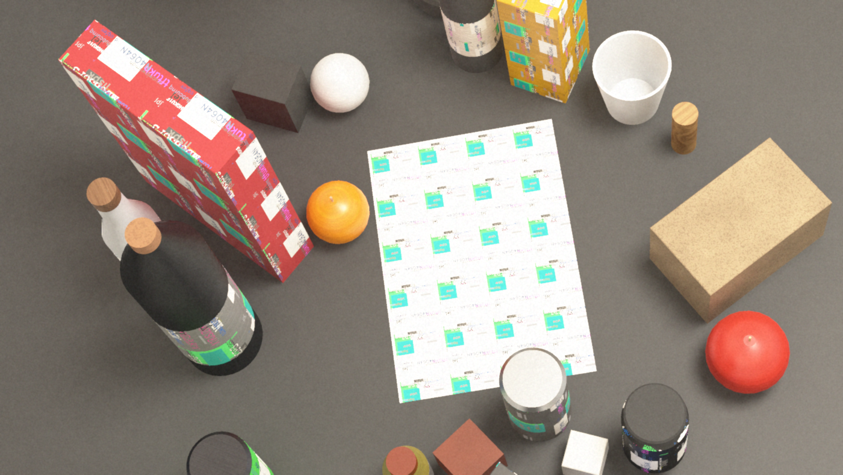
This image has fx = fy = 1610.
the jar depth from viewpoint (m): 1.54
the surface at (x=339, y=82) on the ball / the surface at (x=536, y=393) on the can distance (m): 0.44
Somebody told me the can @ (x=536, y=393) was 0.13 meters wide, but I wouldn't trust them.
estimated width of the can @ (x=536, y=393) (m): 0.06
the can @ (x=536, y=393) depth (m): 1.56
